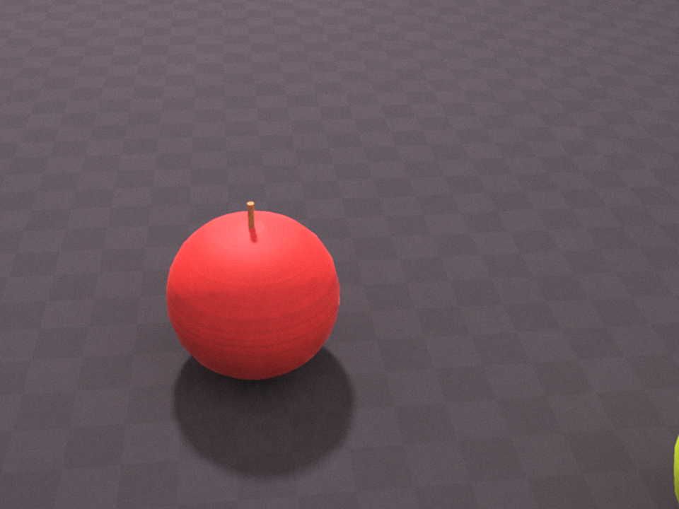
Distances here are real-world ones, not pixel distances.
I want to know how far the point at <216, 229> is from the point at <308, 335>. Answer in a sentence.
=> Going straight from the point at <216, 229> to the point at <308, 335> covers 5.3cm.
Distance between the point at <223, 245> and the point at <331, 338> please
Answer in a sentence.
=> In the real scene, the point at <223, 245> and the point at <331, 338> are separated by 7.6cm, point to point.
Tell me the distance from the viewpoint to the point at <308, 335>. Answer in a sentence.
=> The camera sees the point at <308, 335> at a depth of 32.3cm.
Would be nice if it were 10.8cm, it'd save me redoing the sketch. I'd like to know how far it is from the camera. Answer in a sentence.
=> Along the camera's viewing axis, the point at <308, 335> is 32.3cm out.
